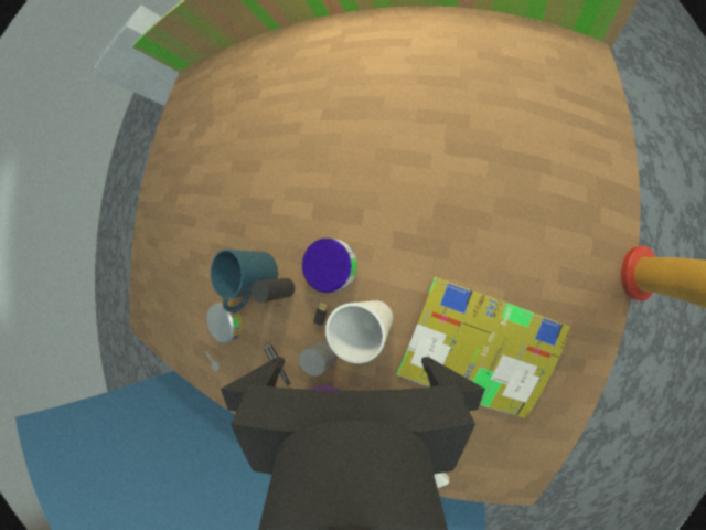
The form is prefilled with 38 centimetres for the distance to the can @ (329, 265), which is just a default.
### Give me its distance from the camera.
39.2 centimetres

